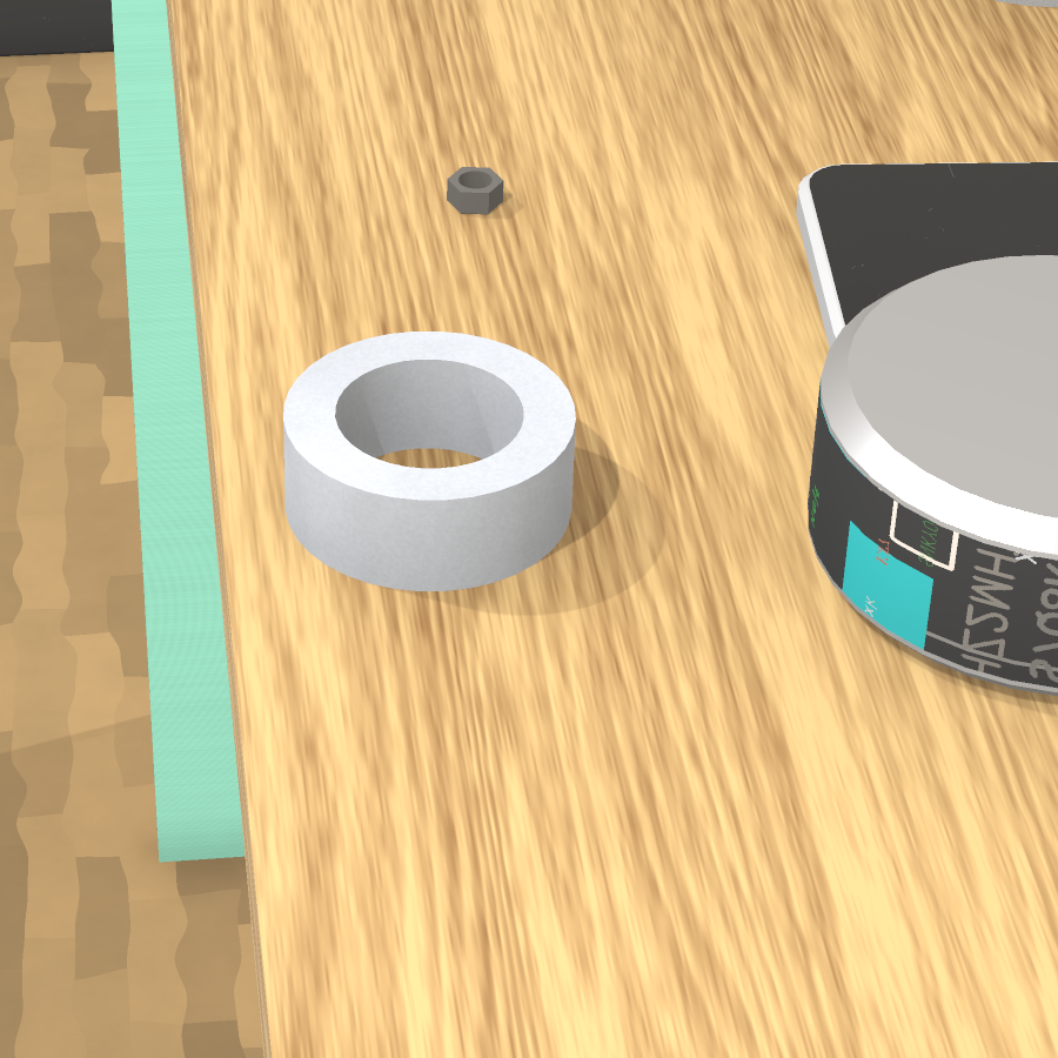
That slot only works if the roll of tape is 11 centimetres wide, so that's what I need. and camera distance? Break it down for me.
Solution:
Actual span ≈ 4.8 cm
Endpoints: (285, 461), (573, 461)
Span in pixels = 573 − 285 = 288 px
Focal length ≈ 3190 px
Distance from the camera = focal length × actual span / span in pixels = 3190 × 4.8 / 288 = 53.2 cm
